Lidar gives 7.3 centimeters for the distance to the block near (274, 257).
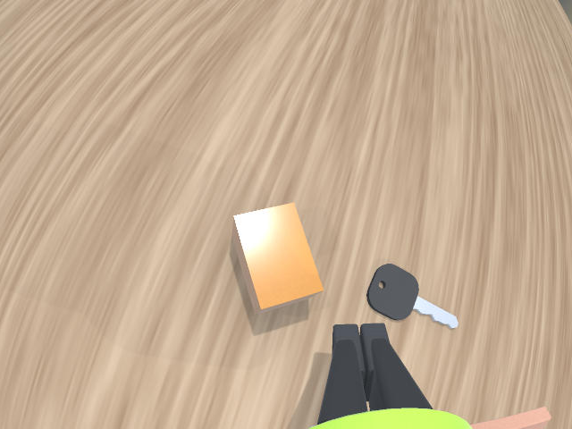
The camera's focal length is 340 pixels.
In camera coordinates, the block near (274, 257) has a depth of 7.3 centimeters.
